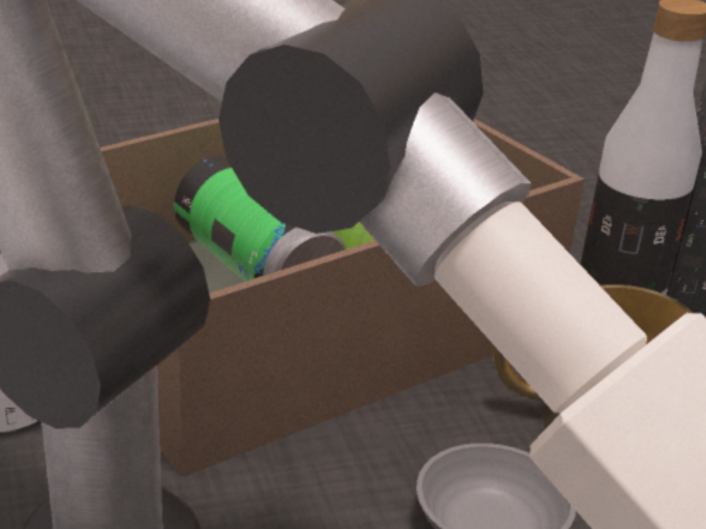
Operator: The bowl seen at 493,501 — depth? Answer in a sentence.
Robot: It's 68.5 cm away.
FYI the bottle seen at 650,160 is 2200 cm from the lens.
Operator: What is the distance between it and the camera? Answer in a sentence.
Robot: That 2200 cm doesn't fit this picture. I'd estimate 76.5 cm.
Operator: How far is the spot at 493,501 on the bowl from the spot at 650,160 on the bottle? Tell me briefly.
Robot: Estimated: 24.1 cm.
